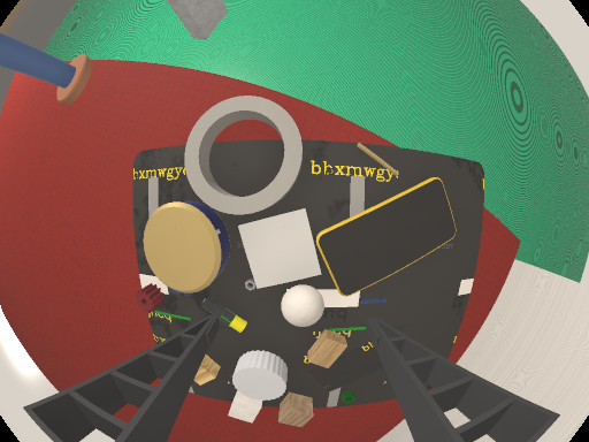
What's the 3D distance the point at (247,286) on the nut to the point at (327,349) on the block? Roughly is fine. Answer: 11 centimetres
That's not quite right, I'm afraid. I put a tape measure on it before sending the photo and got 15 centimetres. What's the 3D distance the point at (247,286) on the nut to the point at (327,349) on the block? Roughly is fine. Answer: 15 centimetres
